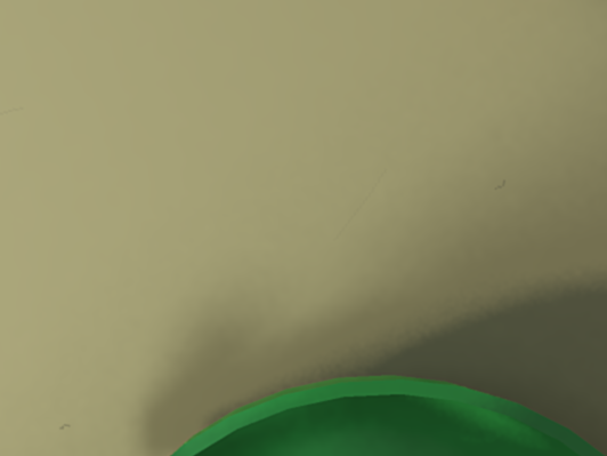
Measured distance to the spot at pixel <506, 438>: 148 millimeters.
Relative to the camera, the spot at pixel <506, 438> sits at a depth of 148 millimeters.
